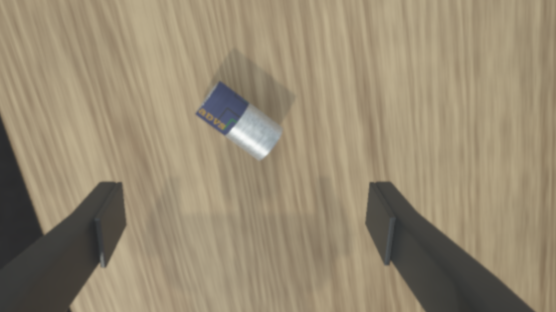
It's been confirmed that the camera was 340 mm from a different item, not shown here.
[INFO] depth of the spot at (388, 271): 349 mm
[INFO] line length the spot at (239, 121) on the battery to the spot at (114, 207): 137 mm
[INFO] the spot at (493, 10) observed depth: 289 mm
